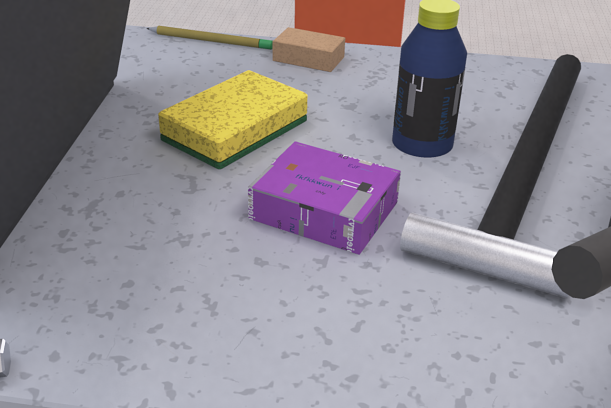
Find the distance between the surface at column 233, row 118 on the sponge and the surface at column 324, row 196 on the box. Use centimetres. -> roughly 13.1 cm
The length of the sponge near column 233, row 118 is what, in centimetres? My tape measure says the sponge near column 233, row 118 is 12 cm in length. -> It's 12 cm long.
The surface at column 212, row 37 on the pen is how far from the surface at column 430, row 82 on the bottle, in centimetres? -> I get 30.3 cm.
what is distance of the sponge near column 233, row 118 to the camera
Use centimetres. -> It's 64.9 cm away.
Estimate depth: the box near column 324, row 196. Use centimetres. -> That's 55.5 cm.
